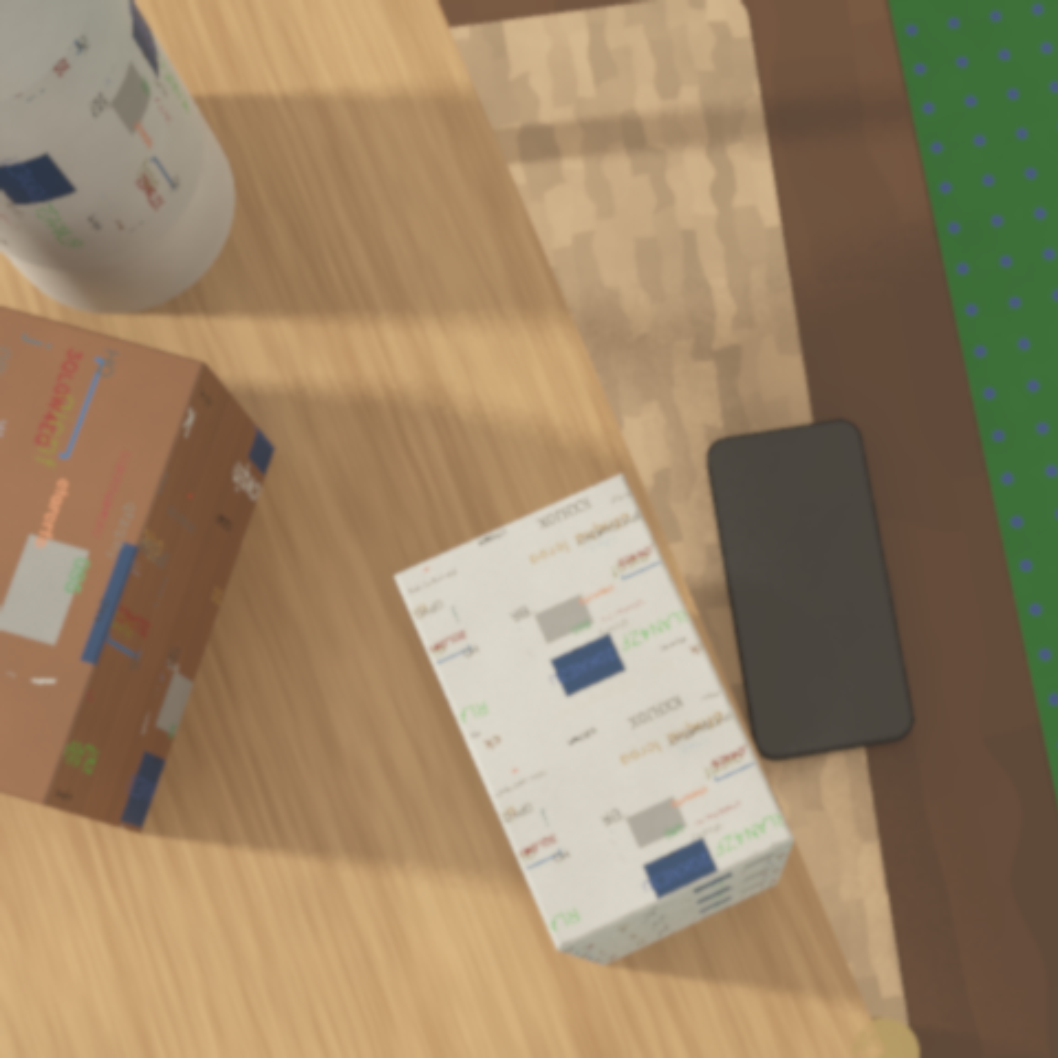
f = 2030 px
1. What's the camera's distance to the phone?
37.6 in
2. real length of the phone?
6.2 in
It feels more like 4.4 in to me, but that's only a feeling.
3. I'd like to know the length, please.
6.2 in
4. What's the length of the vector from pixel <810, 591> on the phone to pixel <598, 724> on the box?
19.9 in
